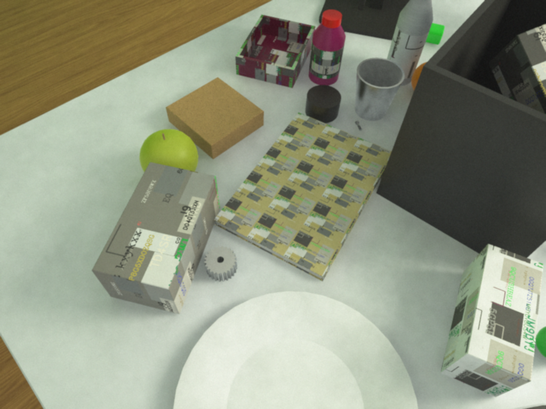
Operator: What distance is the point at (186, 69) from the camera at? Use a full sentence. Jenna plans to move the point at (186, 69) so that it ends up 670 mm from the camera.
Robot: Along the camera's viewing axis, the point at (186, 69) is 768 mm out.
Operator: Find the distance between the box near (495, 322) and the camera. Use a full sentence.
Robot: The distance from the camera to the box near (495, 322) is 438 mm.
